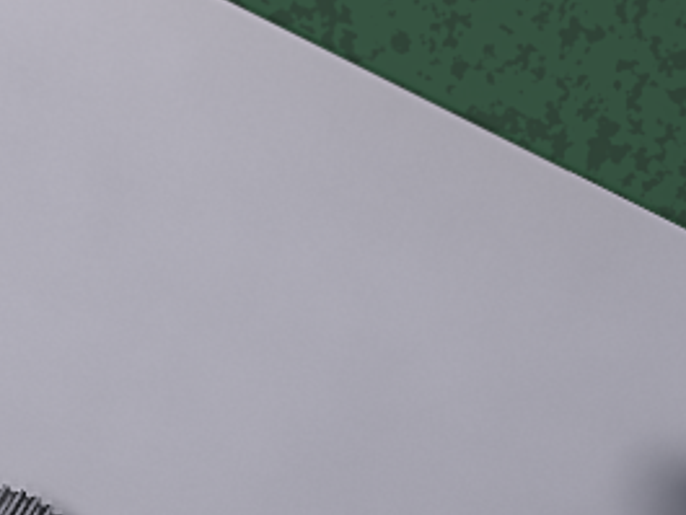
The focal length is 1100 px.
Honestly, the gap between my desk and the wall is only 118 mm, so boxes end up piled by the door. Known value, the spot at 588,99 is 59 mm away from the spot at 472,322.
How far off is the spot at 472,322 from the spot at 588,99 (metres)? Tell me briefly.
0.059 metres, as you mentioned.
